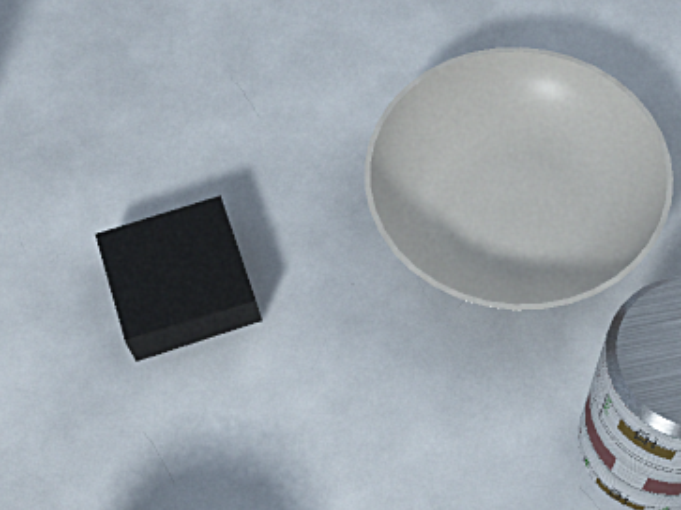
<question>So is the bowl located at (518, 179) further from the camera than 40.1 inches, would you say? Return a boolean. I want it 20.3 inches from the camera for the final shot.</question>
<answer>false</answer>
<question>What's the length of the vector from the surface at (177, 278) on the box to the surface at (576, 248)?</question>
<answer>approximately 8.1 inches</answer>
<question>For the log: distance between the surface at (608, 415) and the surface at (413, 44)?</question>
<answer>approximately 11.2 inches</answer>
